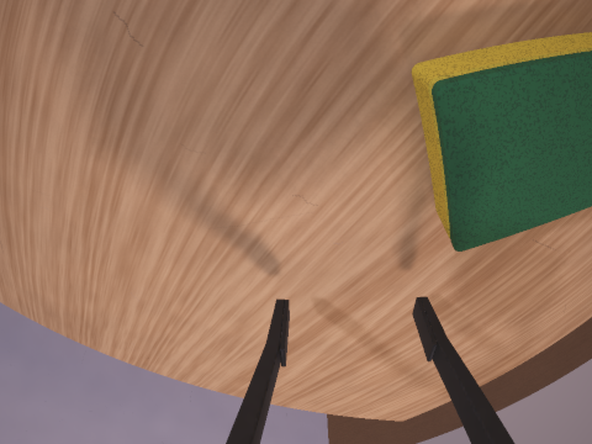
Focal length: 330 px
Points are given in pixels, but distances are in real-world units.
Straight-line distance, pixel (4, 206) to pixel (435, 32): 22.6 cm.
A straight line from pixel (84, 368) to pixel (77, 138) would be 39.6 cm long.
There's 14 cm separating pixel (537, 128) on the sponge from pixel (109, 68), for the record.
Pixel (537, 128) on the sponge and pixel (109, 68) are 14 cm apart.
